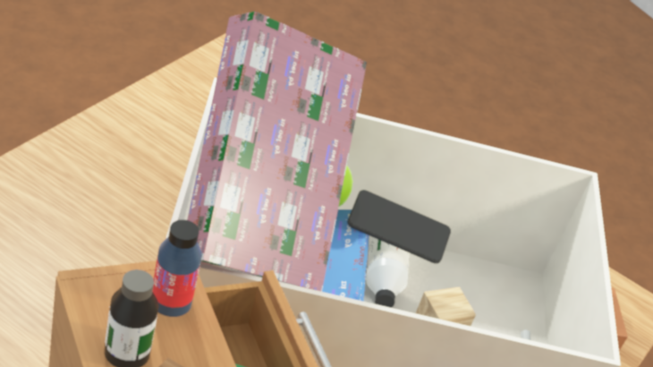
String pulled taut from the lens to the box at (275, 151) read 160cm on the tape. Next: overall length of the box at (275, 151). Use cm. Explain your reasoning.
Depth ≈ 160.0 cm (your figure)
Edges: (250, 274), (300, 33)
Apparent span = √((300 - 250)² + (274 - 33)²) = 246 px
Focal length ≈ 1120 px
Real span = depth · apparent span / focal length = 160.0 · 246 / 1120 = 35.1 cm
